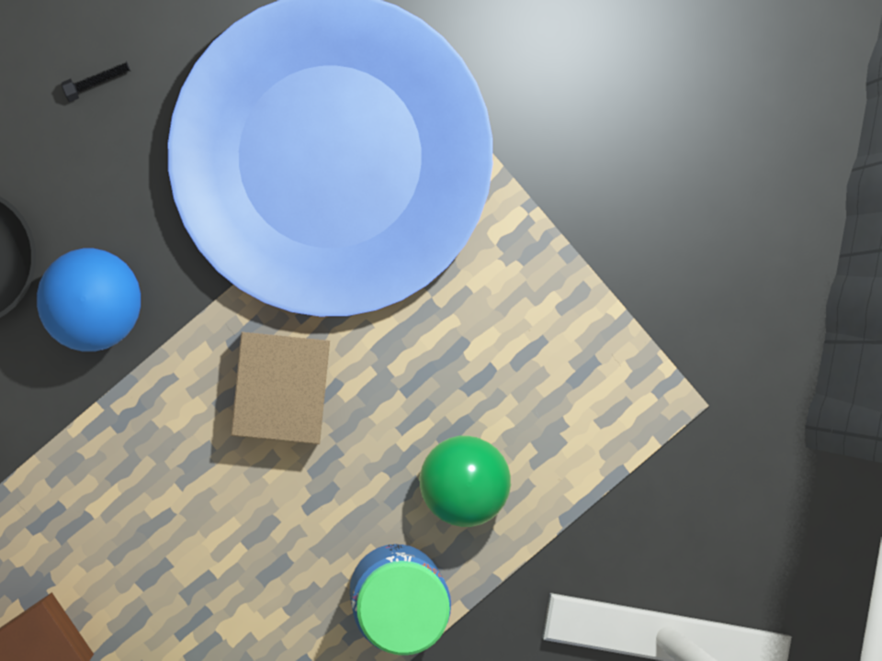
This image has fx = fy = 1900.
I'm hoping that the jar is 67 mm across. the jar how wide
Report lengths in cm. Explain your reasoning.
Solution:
Depth: about 116.4 cm
Opposite edges: (356, 621), (442, 578)
Size in pixels = sqrt((442 - 356)^2 + (621 - 578)^2) = 96 px
True size = depth * size in pixels / focal length = 116.4 * 96 / 1900 = 5.9 cm
